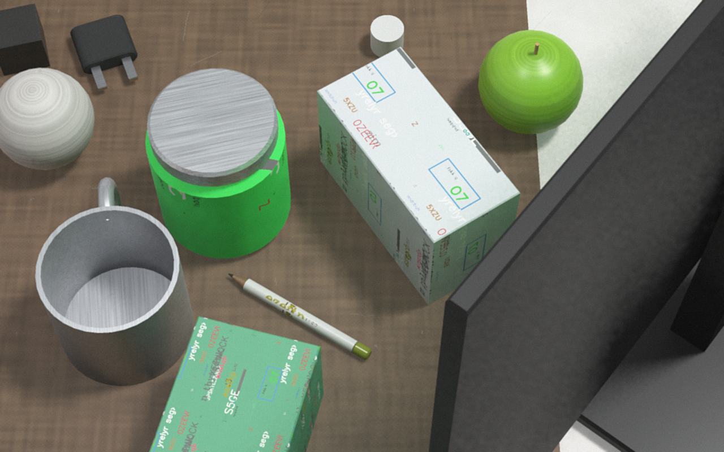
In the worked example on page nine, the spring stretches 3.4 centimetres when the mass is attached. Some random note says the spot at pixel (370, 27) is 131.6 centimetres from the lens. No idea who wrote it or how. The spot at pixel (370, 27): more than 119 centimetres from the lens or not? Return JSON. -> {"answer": false}
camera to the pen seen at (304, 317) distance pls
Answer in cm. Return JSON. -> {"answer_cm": 88.3}
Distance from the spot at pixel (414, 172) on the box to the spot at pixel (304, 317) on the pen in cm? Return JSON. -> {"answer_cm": 11.8}
